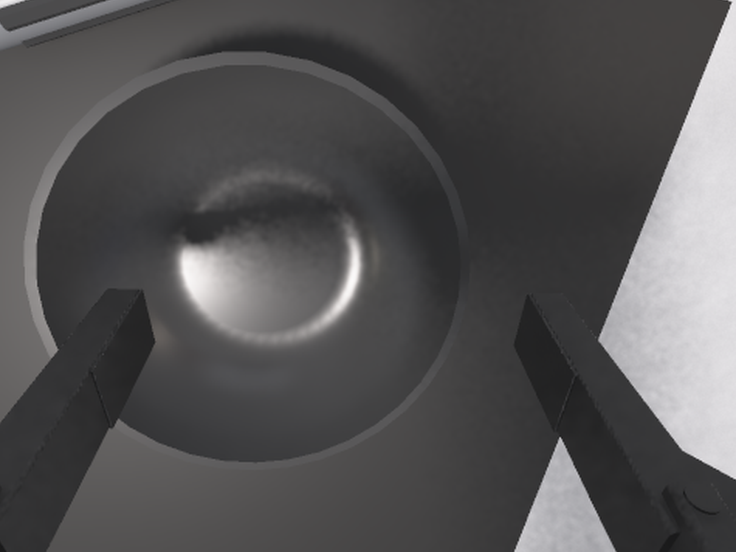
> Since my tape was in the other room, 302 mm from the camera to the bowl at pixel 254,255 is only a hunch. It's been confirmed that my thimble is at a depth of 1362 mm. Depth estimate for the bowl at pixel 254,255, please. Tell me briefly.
Looks like 164 mm.
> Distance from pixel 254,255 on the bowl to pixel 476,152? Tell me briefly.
It's about 83 mm.
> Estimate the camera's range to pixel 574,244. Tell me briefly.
About 189 mm from the camera.
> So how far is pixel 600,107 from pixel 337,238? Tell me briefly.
Close to 101 mm.
